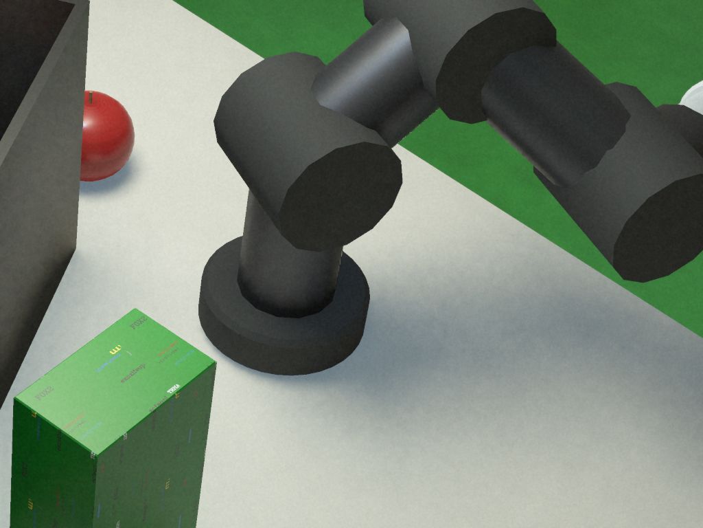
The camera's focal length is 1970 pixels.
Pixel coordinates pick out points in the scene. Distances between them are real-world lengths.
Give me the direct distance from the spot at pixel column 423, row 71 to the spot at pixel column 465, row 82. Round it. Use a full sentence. Measured in 3D, the distance from the spot at pixel column 423, row 71 to the spot at pixel column 465, row 82 is 3 centimeters.
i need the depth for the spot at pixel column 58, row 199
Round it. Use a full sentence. Measured from the camera, the spot at pixel column 58, row 199 is 133 centimeters away.
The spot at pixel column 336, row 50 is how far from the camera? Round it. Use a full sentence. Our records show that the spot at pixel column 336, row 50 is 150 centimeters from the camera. Seen from the camera, the spot at pixel column 336, row 50 lies at a depth of 150 centimeters.
